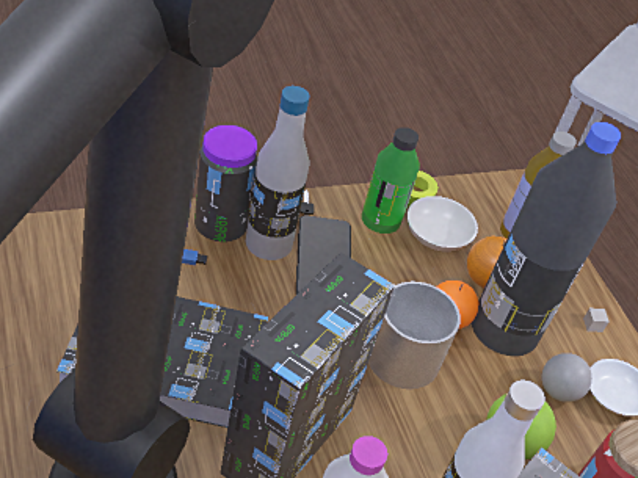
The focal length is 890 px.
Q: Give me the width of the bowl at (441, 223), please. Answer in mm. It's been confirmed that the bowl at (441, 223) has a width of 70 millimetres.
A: 70
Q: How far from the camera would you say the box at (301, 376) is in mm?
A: 572
